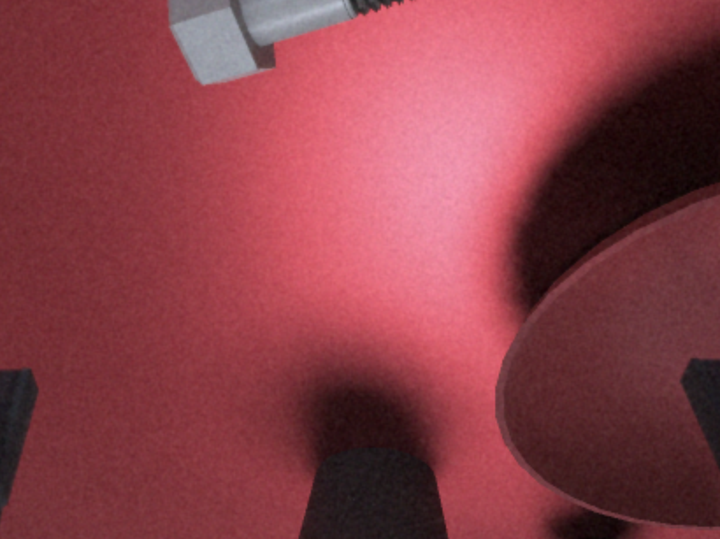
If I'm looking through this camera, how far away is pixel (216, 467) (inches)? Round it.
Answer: 16
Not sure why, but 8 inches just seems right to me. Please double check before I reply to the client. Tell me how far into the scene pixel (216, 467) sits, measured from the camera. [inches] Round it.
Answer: 16
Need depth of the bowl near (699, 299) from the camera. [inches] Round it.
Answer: 12
